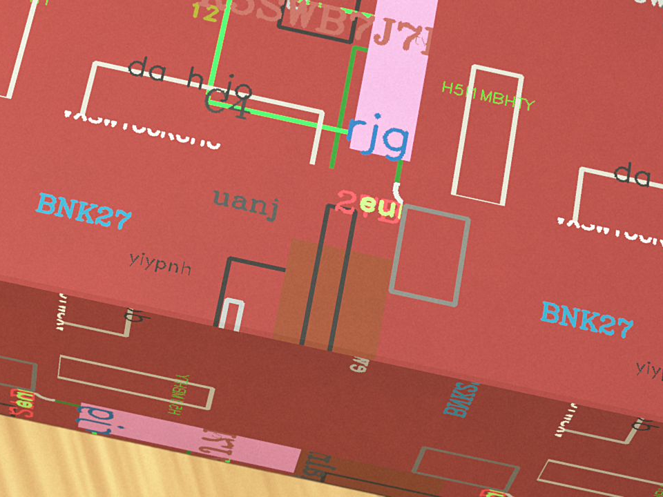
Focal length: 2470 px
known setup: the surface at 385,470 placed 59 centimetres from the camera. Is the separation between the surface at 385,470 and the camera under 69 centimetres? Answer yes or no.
yes

